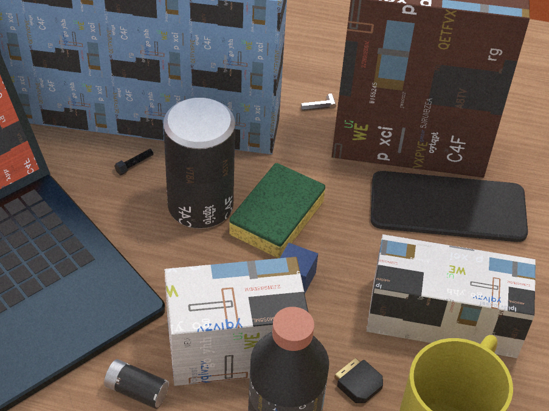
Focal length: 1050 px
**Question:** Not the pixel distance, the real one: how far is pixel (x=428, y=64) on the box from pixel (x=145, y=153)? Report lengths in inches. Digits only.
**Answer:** 11.9

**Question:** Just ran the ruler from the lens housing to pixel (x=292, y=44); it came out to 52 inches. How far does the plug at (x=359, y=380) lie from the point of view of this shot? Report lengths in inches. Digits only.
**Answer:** 38.9

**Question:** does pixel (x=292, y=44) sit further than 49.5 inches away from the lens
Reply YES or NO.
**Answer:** YES.

